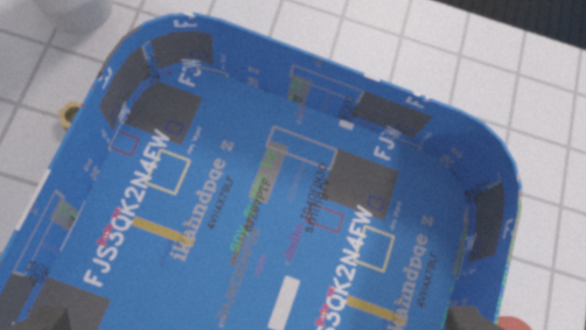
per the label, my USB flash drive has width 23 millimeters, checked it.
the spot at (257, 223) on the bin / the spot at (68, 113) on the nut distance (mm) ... 151
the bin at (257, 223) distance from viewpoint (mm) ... 354
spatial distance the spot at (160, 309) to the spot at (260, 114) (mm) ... 151
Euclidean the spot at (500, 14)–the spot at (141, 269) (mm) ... 1427
